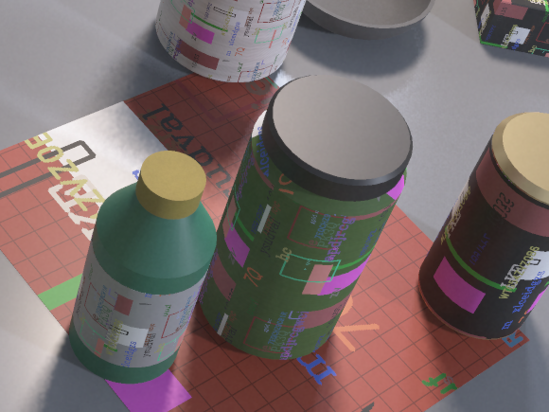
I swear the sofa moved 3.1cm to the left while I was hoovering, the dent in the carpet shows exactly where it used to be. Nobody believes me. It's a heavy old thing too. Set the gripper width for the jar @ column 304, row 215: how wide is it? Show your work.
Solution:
Depth ≈ 65.9 cm
Opposite edges: (234, 184), (372, 250)
Apparent size = √((372 − 234)² + (250 − 184)²) = 153 px
Focal length ≈ 1360 px
Actual size = depth × apparent size ÷ focal length = 65.9 × 153 ÷ 1360 = 7.4 cm
